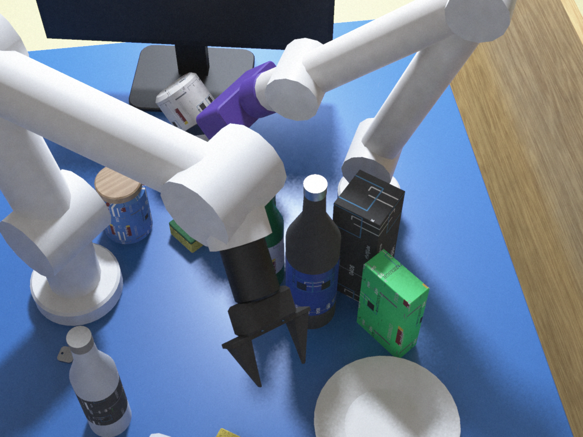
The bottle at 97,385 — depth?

109.9 cm.

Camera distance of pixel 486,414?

123.6 cm.

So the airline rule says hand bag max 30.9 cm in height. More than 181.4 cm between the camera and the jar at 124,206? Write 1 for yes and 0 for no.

0

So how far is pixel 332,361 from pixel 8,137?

55.3 cm.

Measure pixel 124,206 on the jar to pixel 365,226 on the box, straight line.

38.1 cm.

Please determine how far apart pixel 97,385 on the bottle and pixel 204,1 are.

69.6 cm.

